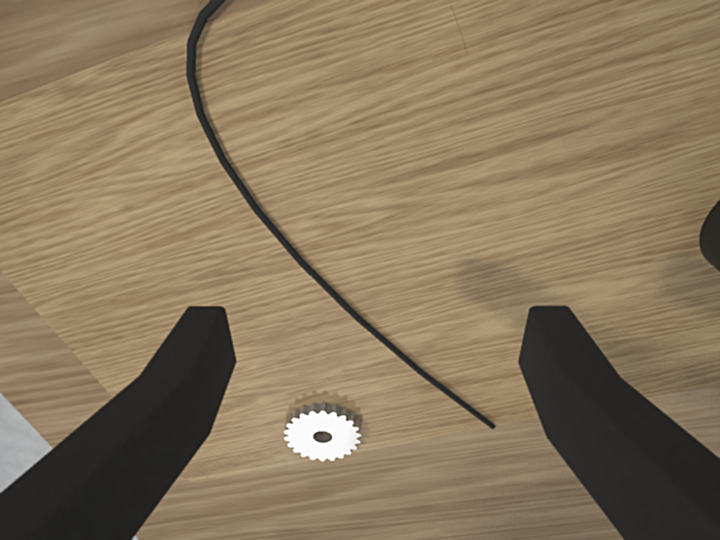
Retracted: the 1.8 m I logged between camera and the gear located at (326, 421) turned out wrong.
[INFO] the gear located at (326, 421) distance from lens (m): 0.264
